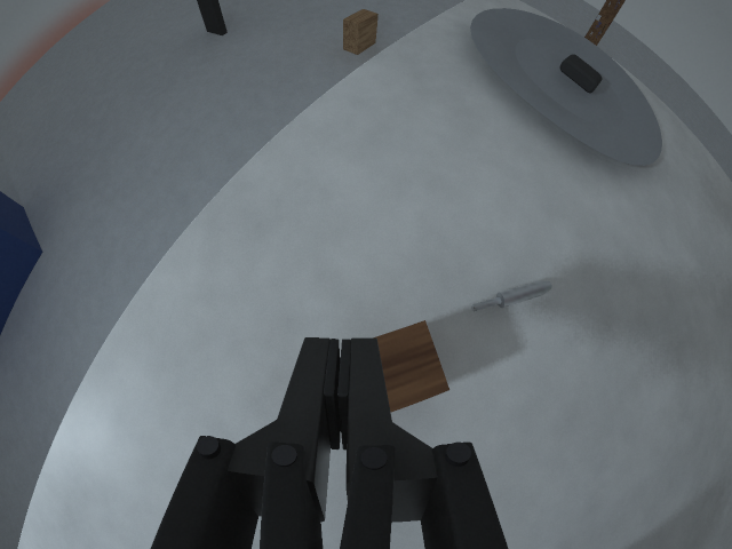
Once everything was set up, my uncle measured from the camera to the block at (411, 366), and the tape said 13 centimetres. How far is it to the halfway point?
6.5 centimetres
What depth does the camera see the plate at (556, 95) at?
22.8 centimetres
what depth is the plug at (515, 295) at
16.4 centimetres
